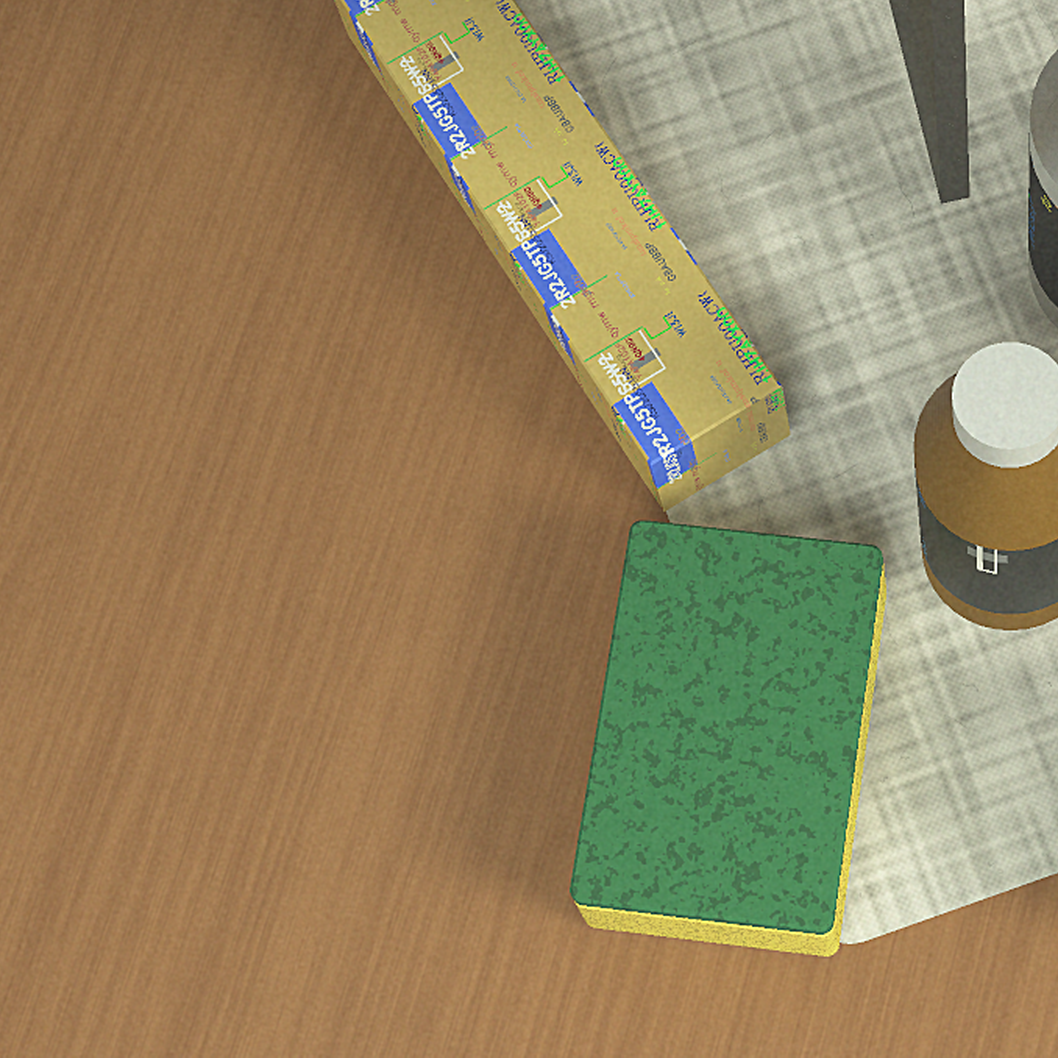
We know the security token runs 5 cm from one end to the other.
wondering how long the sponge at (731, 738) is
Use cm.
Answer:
11.6 cm, roughly.
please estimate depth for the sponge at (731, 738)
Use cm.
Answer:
Looks like 85.5 cm.
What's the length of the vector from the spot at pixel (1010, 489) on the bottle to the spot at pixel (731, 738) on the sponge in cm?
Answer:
11 cm or so.
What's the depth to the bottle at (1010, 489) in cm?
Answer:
Around 81.1 cm.
